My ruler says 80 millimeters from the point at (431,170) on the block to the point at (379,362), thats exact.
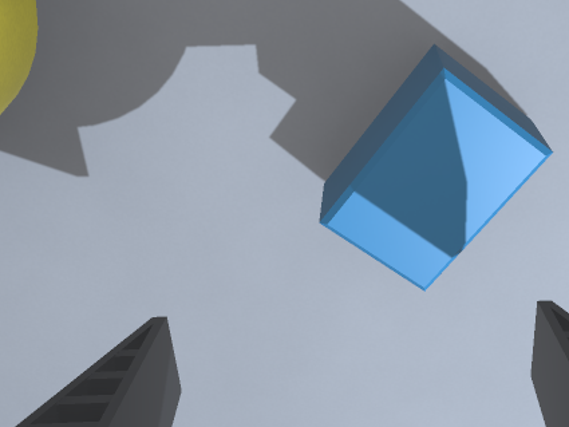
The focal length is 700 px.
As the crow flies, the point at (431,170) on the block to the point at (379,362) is 80 millimeters.
